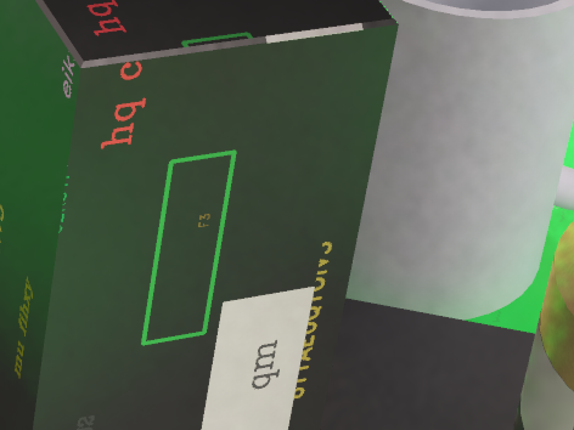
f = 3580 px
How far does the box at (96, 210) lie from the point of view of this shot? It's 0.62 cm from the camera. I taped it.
Roughly 0.623 metres. The 0.62 cm figure must have the wrong number or unit.

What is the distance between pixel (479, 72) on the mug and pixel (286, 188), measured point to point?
The distance is about 0.172 metres.

